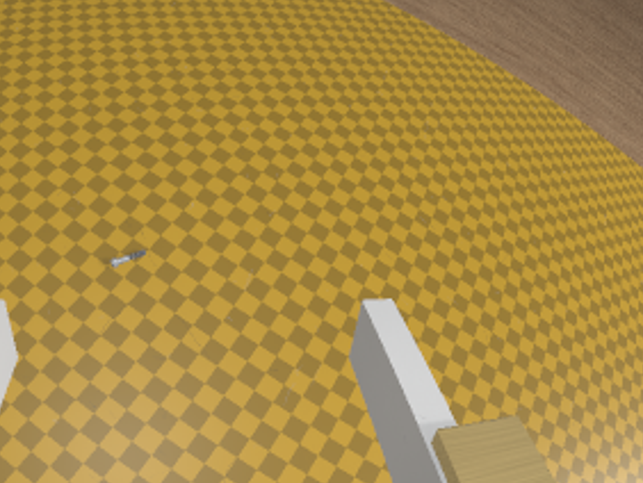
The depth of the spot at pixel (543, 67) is 1.852 m.
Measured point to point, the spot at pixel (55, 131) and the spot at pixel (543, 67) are 1.978 m apart.
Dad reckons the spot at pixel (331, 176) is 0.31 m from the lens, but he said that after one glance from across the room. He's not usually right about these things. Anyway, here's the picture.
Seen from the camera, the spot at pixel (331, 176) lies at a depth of 0.324 m.
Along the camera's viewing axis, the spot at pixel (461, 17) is 1.848 m out.
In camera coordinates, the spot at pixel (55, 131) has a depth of 0.275 m.
